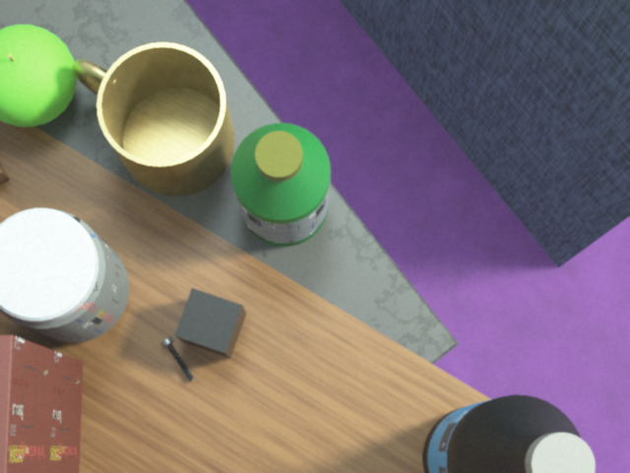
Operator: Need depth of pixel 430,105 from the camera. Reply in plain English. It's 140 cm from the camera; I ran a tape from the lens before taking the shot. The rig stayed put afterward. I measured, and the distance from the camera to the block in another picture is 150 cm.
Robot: It's 140 cm away.
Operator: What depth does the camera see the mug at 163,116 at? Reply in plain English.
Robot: That's 70 cm.
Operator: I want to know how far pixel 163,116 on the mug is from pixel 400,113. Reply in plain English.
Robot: 74 cm
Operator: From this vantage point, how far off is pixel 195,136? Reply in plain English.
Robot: 70 cm from the camera.
